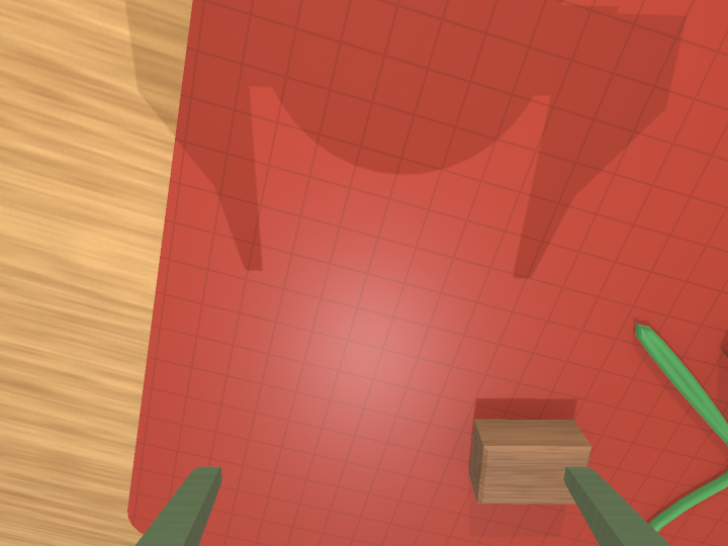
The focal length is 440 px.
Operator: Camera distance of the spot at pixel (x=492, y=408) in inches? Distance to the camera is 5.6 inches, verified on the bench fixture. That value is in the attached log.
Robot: 5.6 inches
